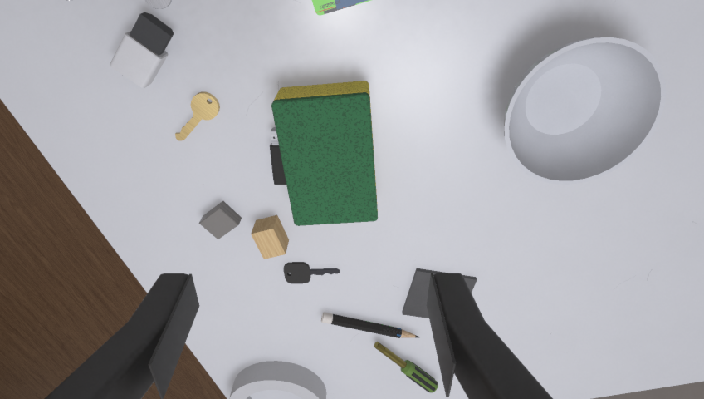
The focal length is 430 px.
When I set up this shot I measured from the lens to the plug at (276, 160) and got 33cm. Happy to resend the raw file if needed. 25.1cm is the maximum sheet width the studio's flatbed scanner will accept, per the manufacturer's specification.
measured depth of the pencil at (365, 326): 42.8cm
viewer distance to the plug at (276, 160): 33cm
